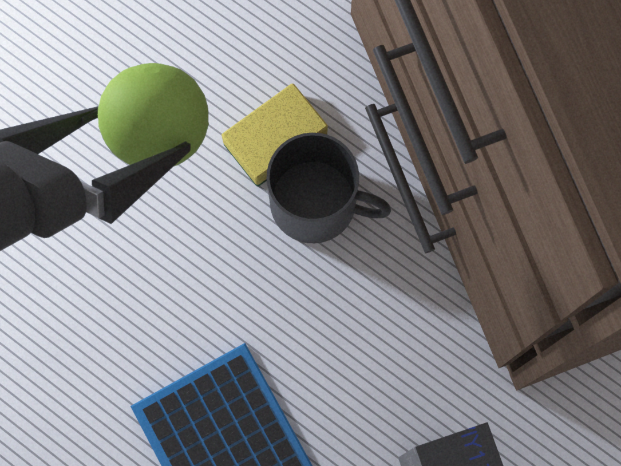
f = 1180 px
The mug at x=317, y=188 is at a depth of 1235 millimeters.
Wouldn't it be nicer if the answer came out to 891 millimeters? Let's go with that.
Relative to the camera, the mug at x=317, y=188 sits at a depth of 1235 millimeters.
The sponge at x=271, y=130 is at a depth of 1220 millimeters.
